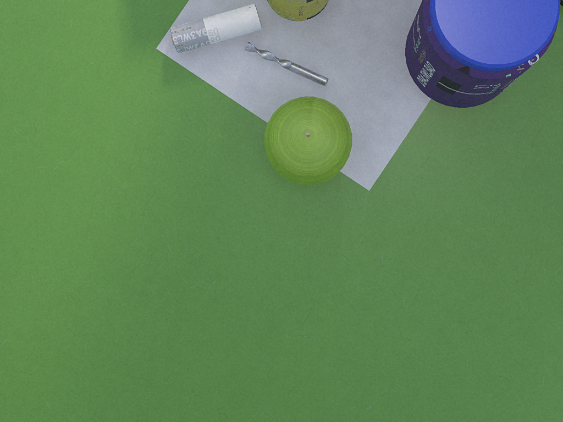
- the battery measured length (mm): 70
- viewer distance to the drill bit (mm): 740
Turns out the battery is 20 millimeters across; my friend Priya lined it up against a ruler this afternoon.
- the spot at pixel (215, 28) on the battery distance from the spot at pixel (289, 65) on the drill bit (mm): 64
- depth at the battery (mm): 715
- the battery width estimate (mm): 20
